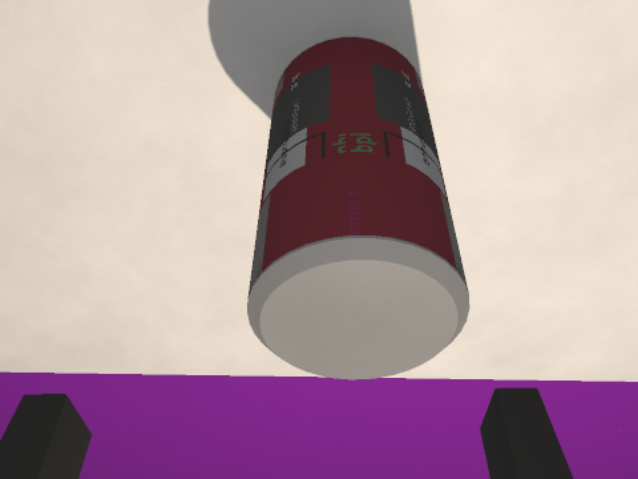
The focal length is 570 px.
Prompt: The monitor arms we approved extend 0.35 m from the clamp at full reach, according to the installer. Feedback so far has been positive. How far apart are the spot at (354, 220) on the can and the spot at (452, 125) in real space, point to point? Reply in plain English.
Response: Straight-line distance, the spot at (354, 220) on the can to the spot at (452, 125): 0.13 m.

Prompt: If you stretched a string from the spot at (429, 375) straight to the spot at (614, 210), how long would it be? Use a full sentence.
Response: The straight-line distance between the spot at (429, 375) and the spot at (614, 210) is 0.179 m.

